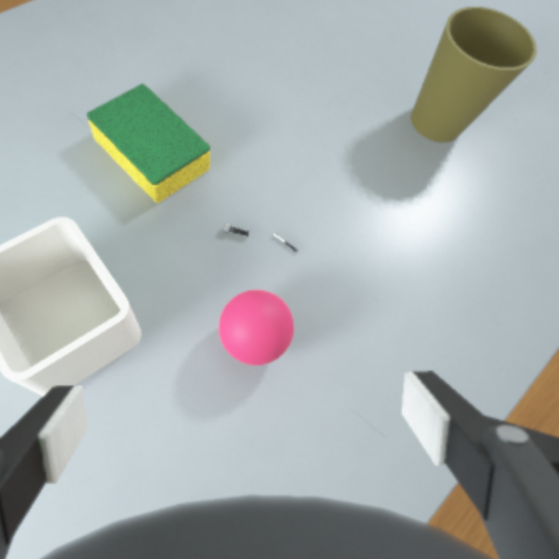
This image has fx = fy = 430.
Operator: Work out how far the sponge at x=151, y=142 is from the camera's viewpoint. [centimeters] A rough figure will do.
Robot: about 38 centimetres
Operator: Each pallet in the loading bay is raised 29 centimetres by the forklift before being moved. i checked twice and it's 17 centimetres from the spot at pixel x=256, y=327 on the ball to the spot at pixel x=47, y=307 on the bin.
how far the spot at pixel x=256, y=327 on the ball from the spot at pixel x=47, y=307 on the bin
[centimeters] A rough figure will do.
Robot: 17 centimetres
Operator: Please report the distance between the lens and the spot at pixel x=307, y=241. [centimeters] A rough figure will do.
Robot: about 40 centimetres
